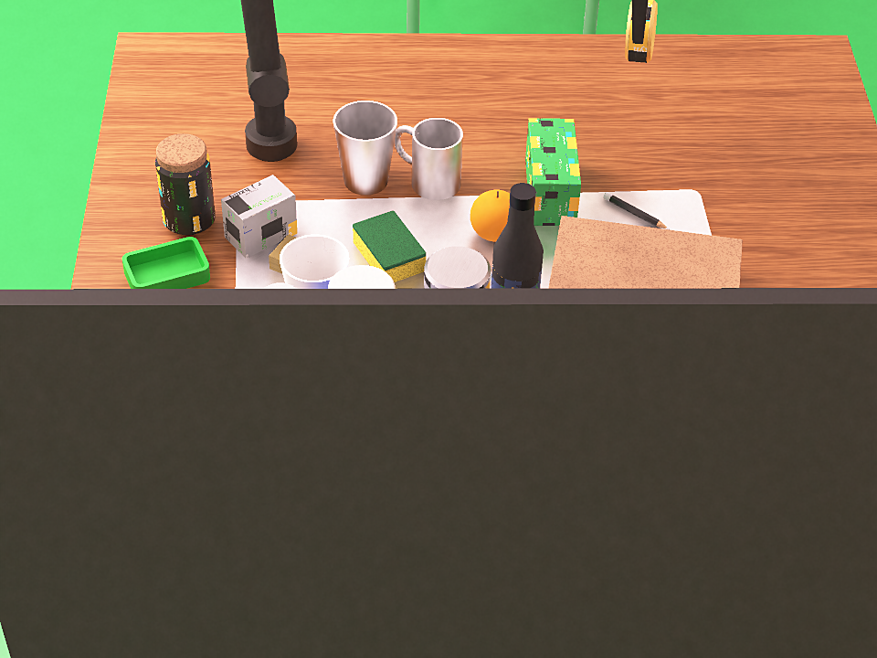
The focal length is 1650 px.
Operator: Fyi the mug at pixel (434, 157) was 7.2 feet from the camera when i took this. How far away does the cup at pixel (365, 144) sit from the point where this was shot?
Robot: 7.1 feet.
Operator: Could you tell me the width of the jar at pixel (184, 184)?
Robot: 0.2 feet.
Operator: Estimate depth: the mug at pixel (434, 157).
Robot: 7.2 feet.
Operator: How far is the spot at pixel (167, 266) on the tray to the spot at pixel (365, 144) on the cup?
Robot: 1 foot.
